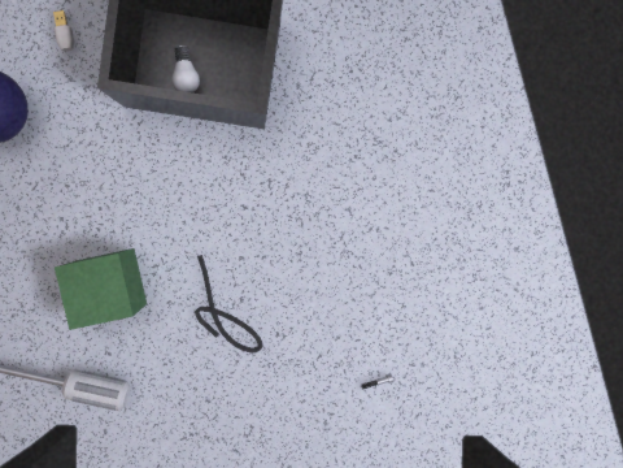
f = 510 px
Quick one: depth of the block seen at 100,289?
14.6 inches
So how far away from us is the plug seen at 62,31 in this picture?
15.5 inches
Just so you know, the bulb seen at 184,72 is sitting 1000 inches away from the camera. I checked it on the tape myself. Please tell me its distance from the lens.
That 1000 inches doesn't fit this picture. I'd estimate 15.4 inches.
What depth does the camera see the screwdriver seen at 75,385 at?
15.6 inches
